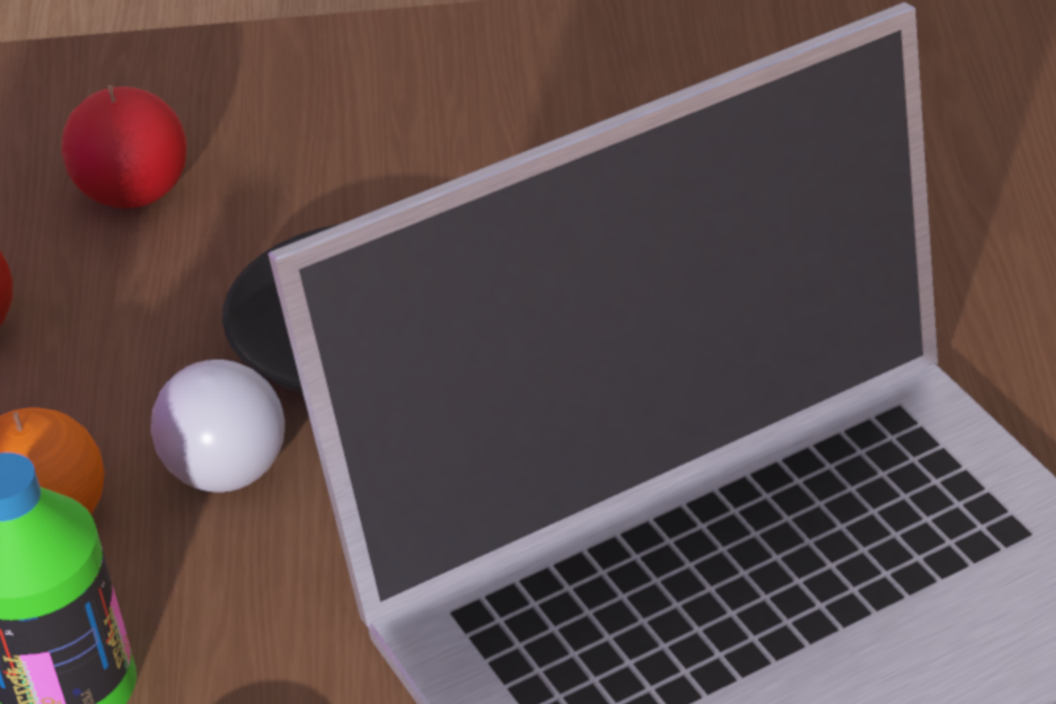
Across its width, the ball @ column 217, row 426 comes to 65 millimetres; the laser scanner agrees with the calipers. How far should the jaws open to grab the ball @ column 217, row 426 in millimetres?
65
